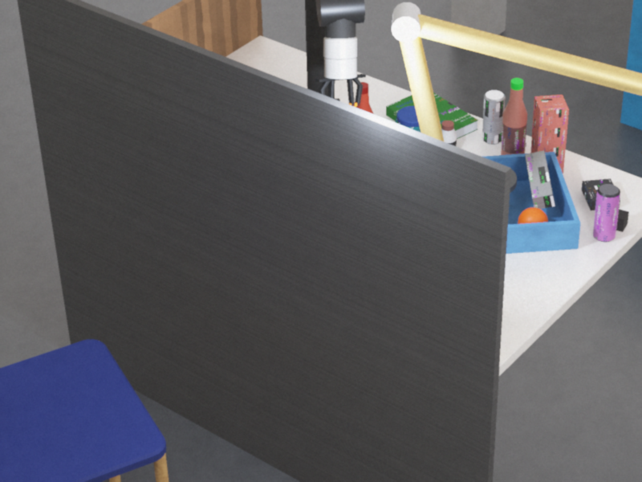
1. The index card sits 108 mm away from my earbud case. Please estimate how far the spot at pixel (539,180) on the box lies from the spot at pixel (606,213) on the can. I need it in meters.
0.19 metres
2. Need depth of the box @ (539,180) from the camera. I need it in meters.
3.68 metres
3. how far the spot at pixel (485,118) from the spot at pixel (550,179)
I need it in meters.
0.25 metres
